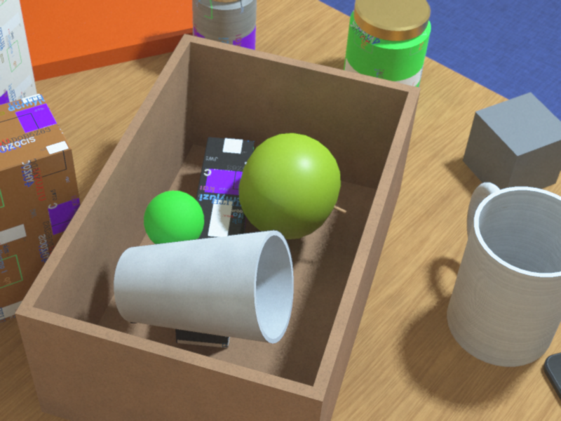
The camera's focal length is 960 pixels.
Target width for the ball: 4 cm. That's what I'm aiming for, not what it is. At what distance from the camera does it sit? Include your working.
Actual size ≈ 4.1 cm
Endpoints: (144, 220), (202, 213)
Size in the image = sqrt((202 - 144)^2 + (220 - 213)^2) = 58 px
Distance from the camera = focal length * actual size / size in the image = 960 * 4.1 / 58 = 67.9 cm
